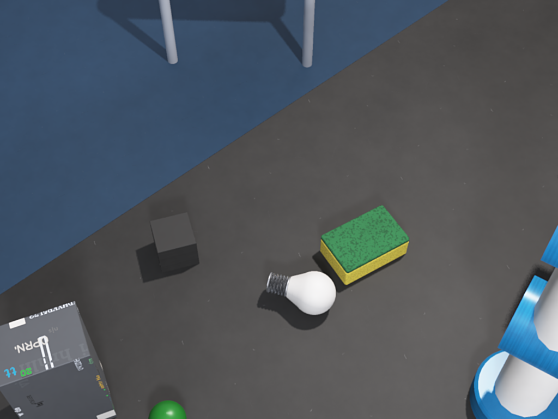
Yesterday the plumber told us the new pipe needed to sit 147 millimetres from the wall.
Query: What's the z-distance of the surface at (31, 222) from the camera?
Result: 2025 millimetres
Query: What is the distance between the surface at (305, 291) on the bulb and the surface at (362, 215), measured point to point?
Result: 141 millimetres
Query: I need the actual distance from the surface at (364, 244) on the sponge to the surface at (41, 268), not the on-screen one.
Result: 413 millimetres
